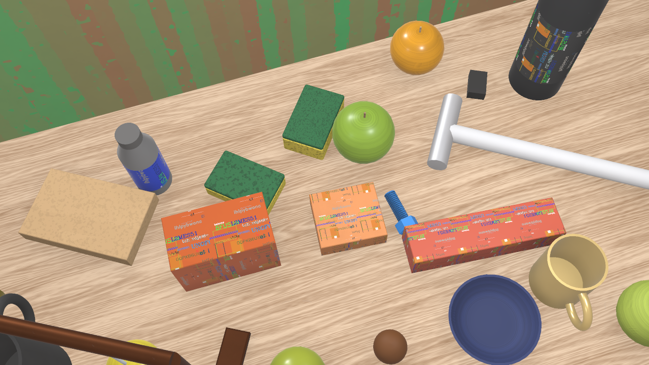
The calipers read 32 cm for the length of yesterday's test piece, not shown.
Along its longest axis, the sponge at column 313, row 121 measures 9.7 cm.
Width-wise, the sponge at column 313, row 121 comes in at 6 cm.
